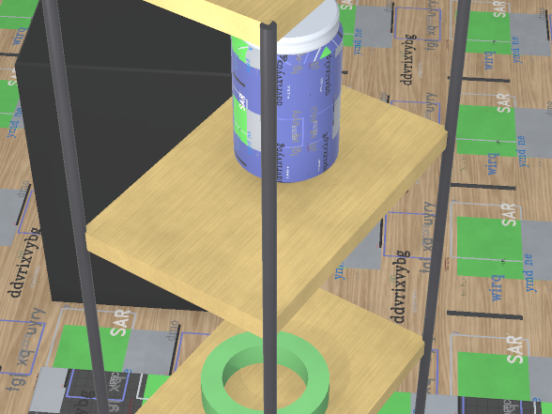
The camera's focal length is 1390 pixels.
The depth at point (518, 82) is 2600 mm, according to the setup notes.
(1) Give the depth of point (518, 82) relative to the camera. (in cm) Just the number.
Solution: 260
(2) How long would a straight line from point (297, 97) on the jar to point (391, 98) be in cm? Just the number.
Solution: 181.6
